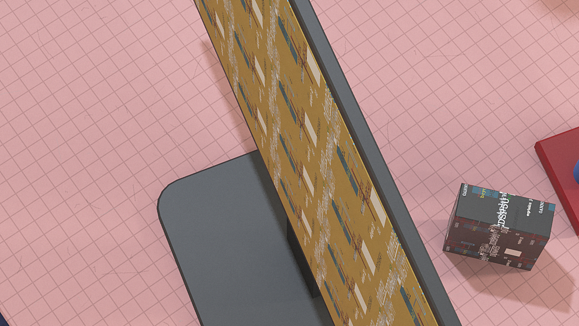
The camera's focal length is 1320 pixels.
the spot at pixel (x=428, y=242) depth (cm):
108
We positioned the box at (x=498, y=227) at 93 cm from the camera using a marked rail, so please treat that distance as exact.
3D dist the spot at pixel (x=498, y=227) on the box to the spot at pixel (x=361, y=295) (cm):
25
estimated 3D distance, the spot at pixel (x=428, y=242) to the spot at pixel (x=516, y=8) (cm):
22
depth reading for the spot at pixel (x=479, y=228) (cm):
94
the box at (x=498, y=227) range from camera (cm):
93
